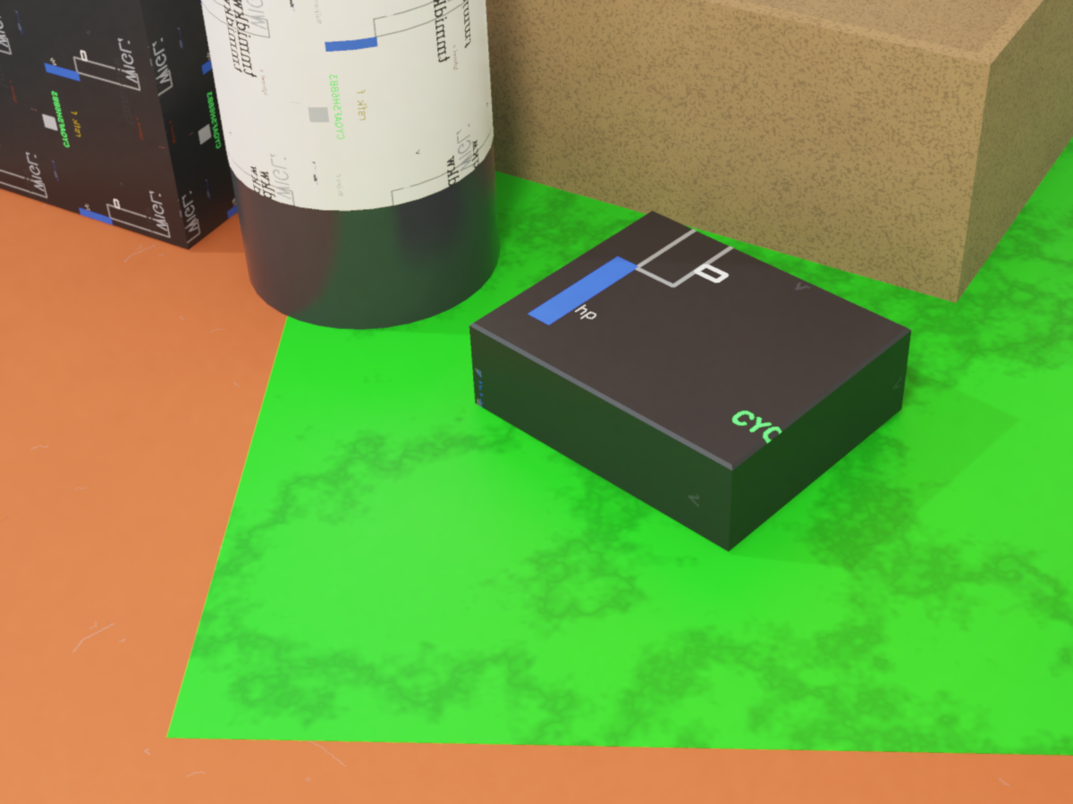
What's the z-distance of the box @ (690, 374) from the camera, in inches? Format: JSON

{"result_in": 16.6}

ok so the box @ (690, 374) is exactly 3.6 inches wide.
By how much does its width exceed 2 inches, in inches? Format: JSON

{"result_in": 1.6}

